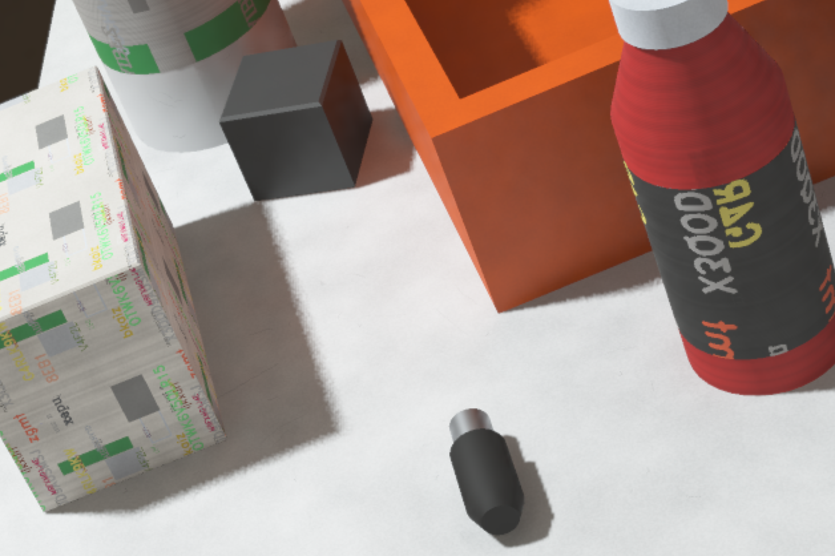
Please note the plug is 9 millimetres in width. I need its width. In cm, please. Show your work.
Physical size ≈ 0.9 cm (from the question)
So the width is 0.9 cm.
